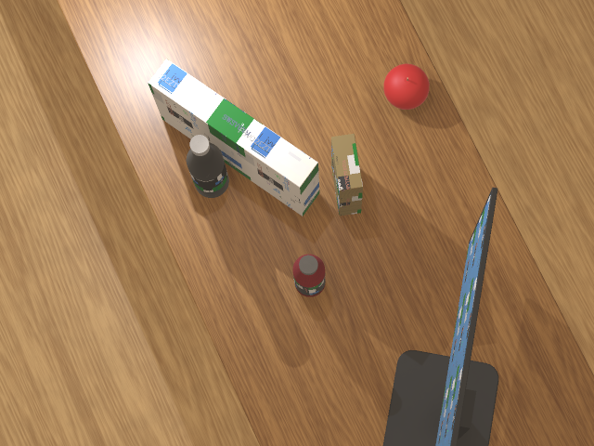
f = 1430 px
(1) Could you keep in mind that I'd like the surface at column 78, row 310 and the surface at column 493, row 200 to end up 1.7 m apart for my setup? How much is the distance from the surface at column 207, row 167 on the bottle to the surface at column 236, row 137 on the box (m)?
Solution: It's about 0.07 m.
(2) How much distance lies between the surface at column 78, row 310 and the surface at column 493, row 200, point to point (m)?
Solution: I get 1.38 m.
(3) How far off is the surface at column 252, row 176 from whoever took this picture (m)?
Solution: 2.42 m, roughly.
